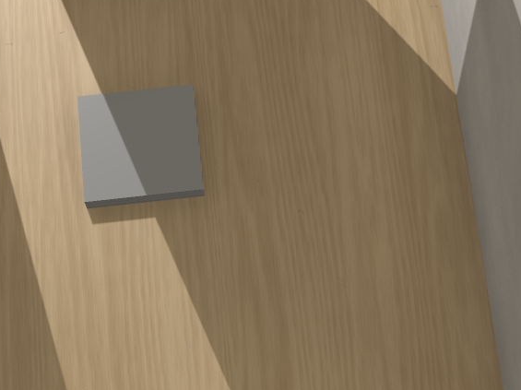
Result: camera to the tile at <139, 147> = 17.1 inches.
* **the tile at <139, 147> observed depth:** 17.1 inches
